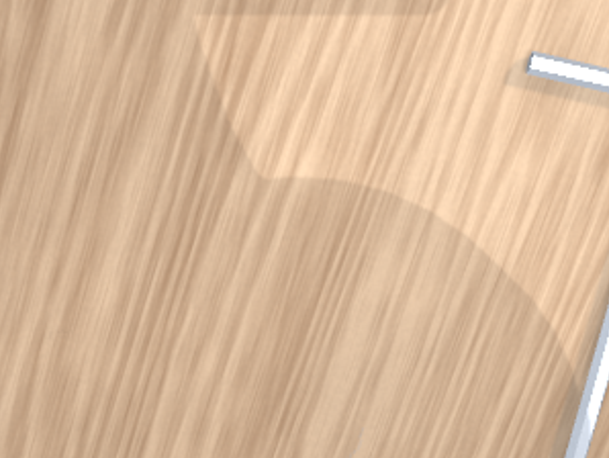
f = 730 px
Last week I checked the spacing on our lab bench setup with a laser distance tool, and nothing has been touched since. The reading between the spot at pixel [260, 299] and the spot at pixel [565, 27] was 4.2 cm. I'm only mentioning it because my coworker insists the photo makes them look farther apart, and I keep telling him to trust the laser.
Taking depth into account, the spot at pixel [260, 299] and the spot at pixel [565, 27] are 4.2 cm apart.
